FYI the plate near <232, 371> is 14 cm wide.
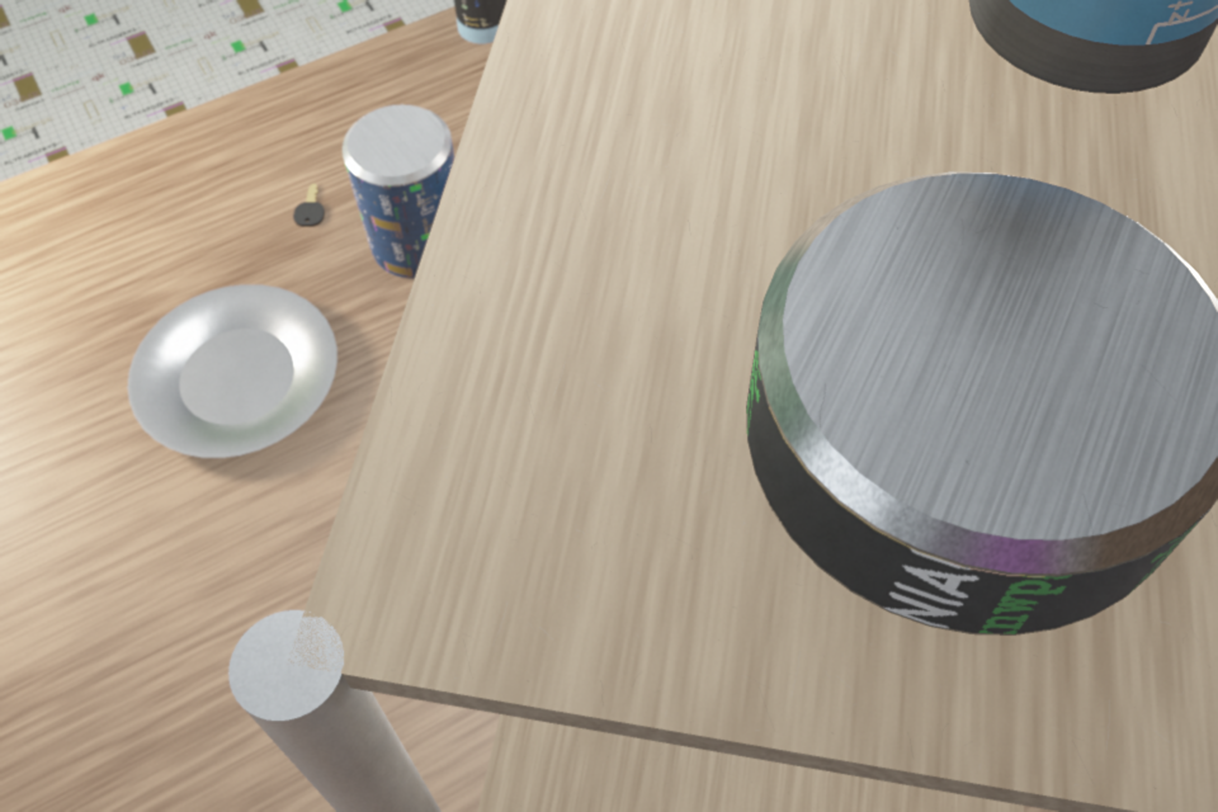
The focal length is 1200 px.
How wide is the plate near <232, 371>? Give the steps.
True size ≈ 14.0 cm (given)
There's nothing to calculate: the width is 14.0 cm.
